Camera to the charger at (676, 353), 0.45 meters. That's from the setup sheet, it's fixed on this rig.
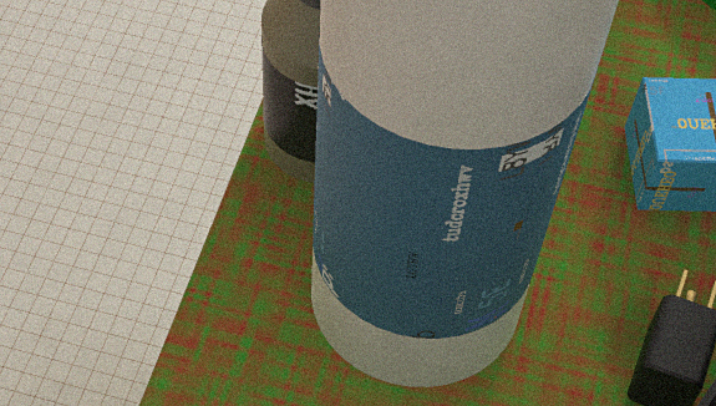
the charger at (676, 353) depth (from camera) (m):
0.45
